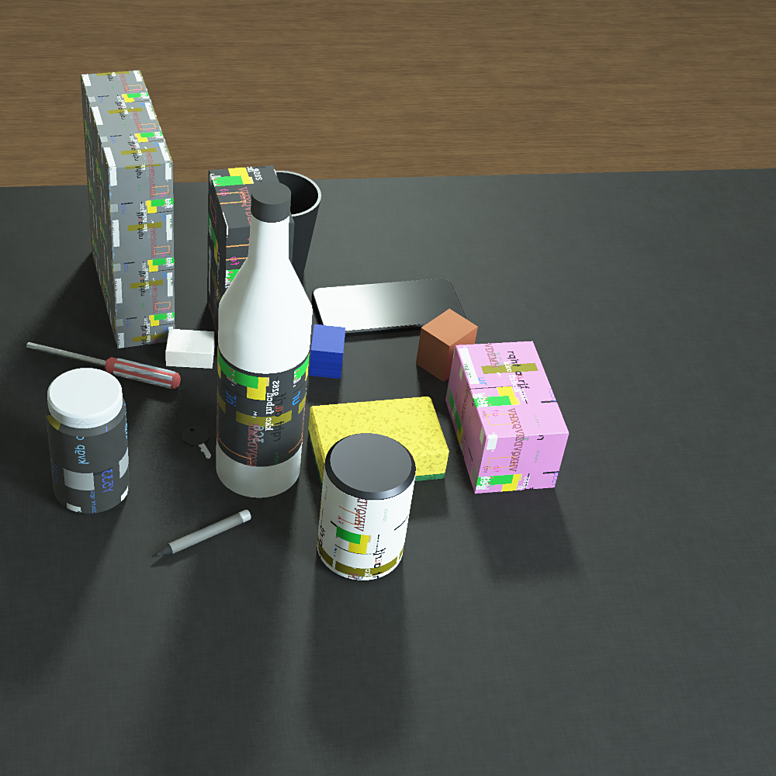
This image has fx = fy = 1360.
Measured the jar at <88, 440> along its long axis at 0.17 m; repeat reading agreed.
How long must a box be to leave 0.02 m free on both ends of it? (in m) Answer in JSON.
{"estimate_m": 0.21}

